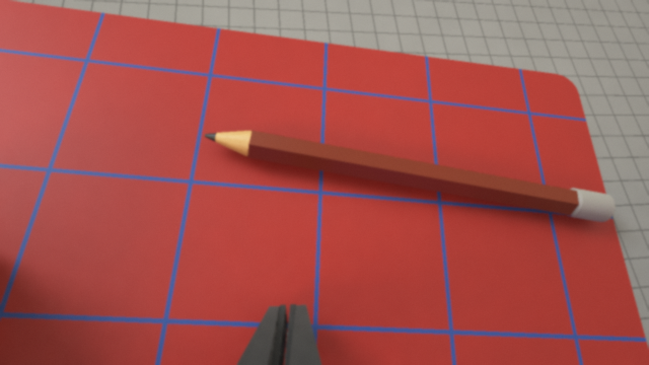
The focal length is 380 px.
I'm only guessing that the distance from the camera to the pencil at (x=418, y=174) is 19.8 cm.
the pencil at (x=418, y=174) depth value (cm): 12.2
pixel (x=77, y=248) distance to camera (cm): 10.7
